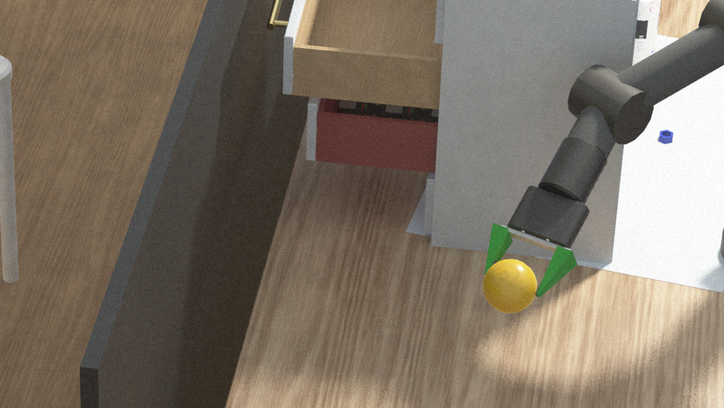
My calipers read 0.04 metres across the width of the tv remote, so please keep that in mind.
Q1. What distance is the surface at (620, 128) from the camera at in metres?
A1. around 3.7 metres

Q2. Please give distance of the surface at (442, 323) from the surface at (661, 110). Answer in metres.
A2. around 0.6 metres

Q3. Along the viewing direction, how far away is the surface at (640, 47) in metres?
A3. around 4.3 metres

